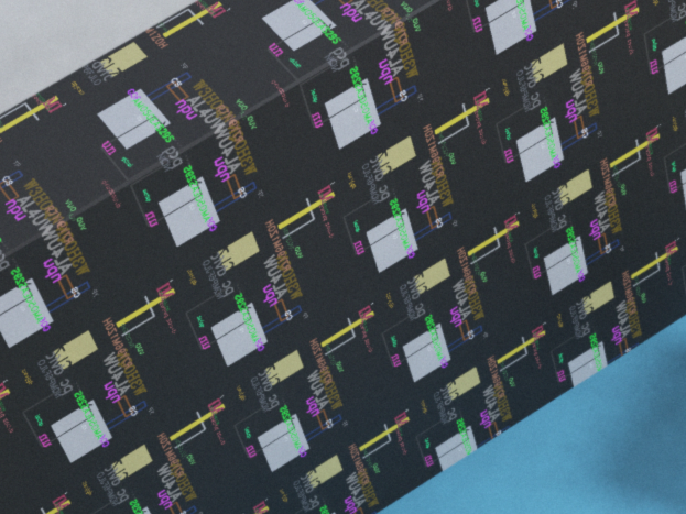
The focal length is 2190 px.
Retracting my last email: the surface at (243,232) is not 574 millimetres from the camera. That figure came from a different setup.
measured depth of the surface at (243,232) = 636 millimetres
